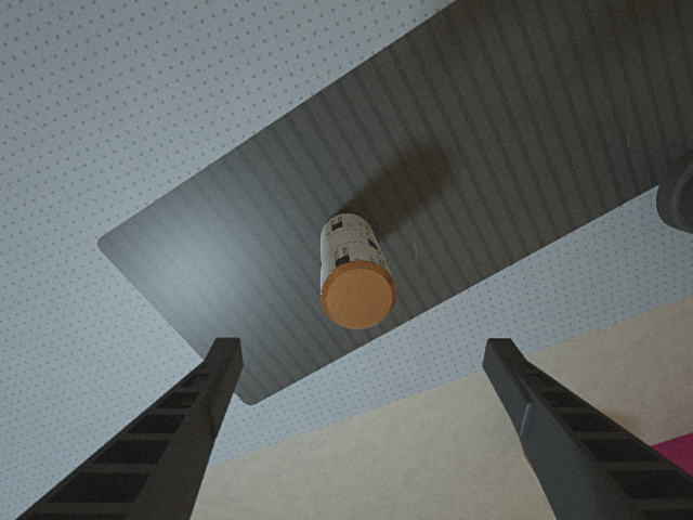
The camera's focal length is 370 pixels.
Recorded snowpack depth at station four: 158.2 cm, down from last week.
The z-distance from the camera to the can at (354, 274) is 24.6 cm.
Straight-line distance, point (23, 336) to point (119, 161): 22.7 cm.
